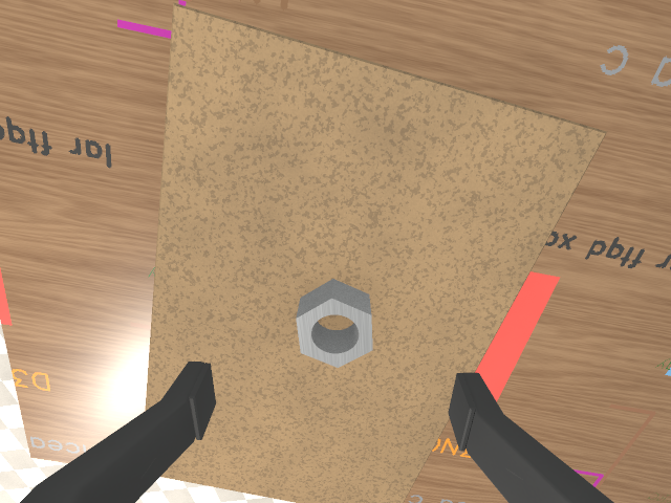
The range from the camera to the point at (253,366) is 19.4 centimeters.
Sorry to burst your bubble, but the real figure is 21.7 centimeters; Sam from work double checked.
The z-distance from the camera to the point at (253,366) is 21.7 centimeters.
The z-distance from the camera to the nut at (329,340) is 19.7 centimeters.
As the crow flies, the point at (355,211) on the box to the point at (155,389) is 16.3 centimeters.
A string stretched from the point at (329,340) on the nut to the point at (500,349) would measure 13.6 centimeters.
